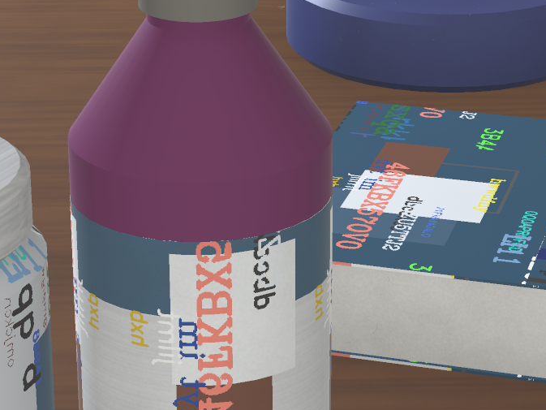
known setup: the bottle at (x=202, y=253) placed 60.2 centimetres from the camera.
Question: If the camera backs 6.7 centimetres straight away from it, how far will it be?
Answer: 66.9 centimetres

